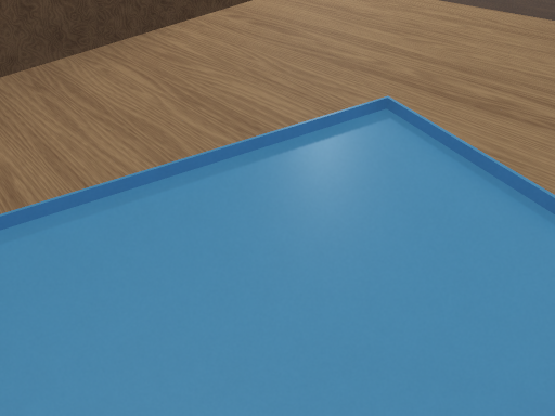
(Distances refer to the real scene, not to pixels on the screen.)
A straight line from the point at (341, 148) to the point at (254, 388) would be 0.173 m long.
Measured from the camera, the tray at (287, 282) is 0.211 m away.
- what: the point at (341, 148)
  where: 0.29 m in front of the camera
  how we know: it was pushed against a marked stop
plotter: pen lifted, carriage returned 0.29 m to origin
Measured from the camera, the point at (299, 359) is 0.175 m away.
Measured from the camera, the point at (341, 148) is 0.29 m away.
